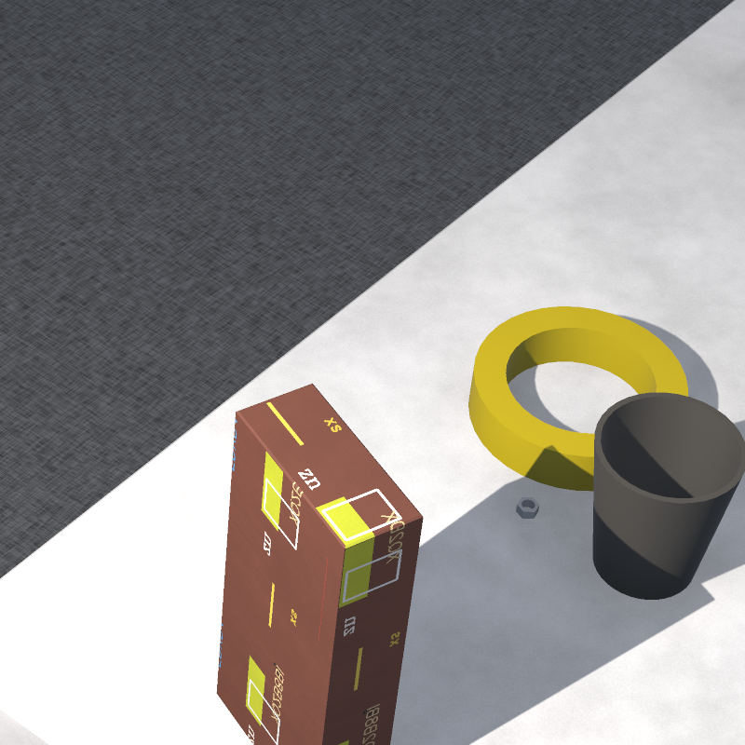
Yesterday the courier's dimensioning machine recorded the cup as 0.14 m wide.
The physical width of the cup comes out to 0.14 m.
